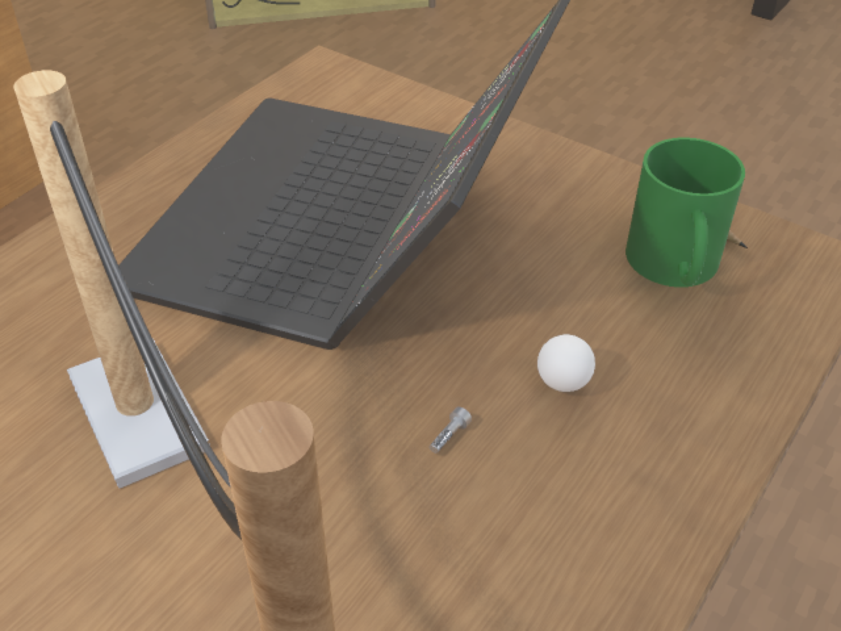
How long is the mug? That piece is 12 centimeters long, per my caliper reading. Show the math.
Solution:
Actual span ≈ 12.0 cm (as stated)
So the length is 12.0 cm.
